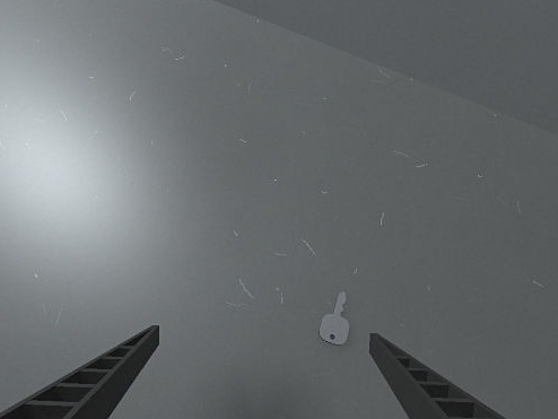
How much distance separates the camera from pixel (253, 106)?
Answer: Approximately 39 cm.
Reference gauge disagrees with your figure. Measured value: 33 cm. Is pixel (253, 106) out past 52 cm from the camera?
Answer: No.
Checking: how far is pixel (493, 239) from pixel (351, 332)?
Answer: Approximately 13 cm.
